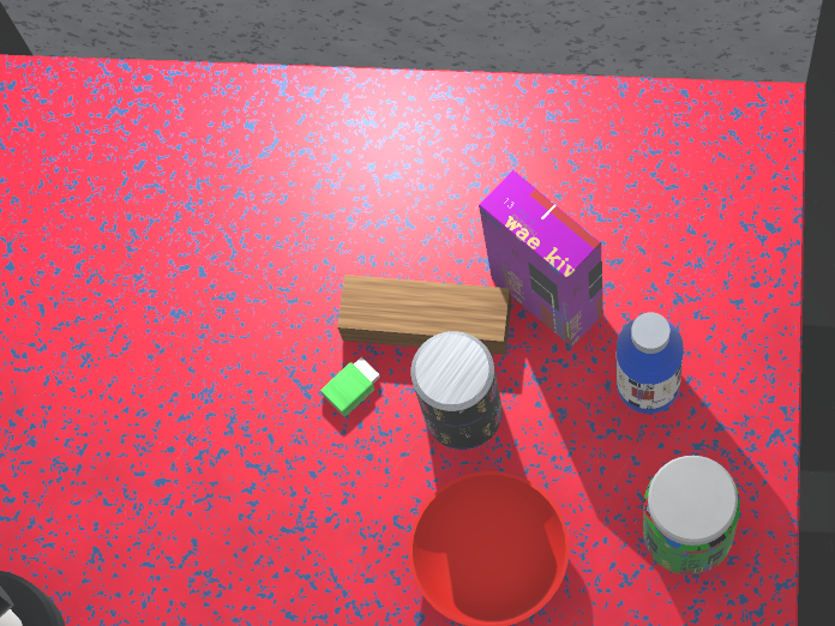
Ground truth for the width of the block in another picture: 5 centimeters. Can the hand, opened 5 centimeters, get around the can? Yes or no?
No.
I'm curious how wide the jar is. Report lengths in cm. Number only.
7
